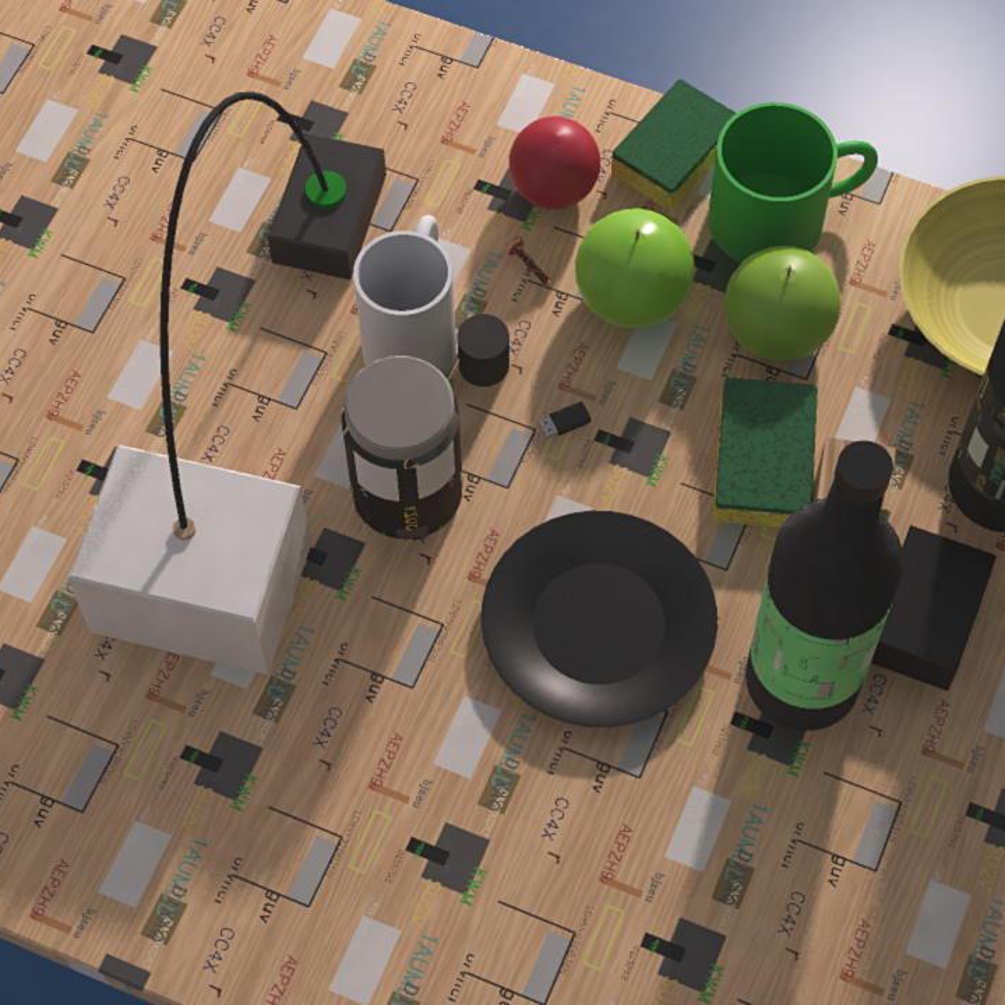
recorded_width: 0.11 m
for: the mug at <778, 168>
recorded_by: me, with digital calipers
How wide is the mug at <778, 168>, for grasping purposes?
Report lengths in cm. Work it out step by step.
Real size = 11.0 cm (as stated)
Answer: 11.0 cm
